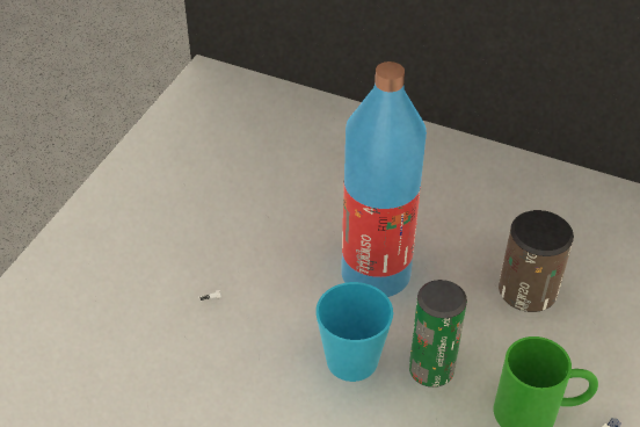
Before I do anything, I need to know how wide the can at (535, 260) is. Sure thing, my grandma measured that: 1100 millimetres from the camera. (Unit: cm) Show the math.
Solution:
Depth = 110.0 cm (as stated)
Edges: (506, 253), (565, 268)
Size in the image = √((565 − 506)² + (268 − 253)²) = 61 px
Focal length ≈ 1000 px
Real size = depth × size in the image / focal length = 110.0 × 61 / 1000 = 6.7 cm
